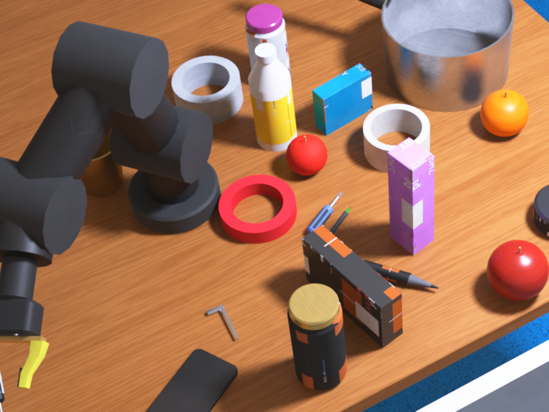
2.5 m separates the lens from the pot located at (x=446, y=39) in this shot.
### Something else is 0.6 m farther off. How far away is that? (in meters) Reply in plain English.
Going by the figure you gave, it's 3.1 m.

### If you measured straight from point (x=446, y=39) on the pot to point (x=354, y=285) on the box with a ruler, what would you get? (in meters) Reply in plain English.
Straight line: 0.7 m.

